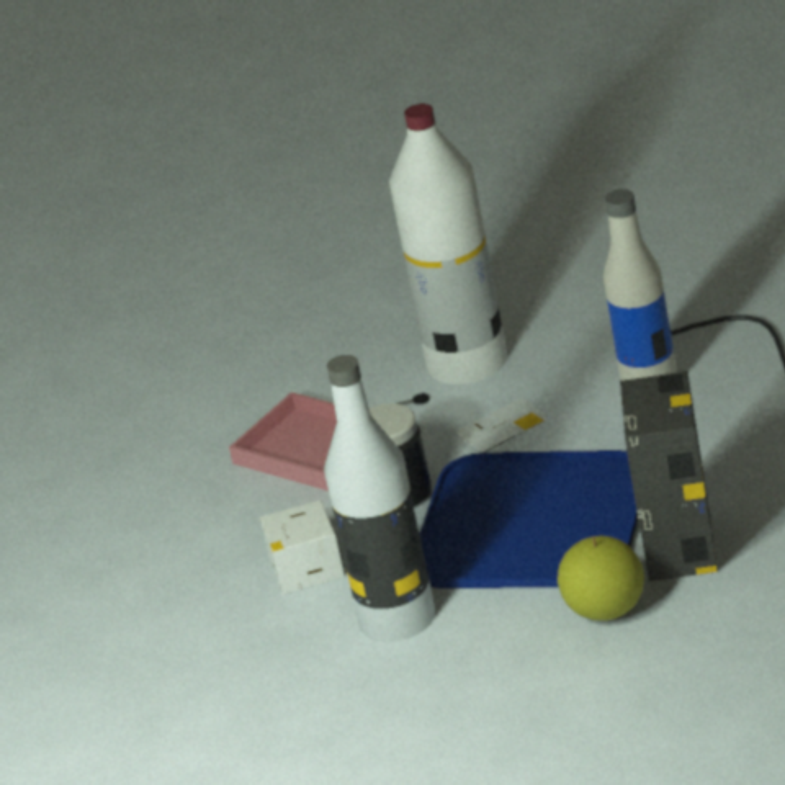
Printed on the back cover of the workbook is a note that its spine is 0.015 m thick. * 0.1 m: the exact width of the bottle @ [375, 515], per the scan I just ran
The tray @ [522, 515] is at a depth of 5.26 m.
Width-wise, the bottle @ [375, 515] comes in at 0.1 m.
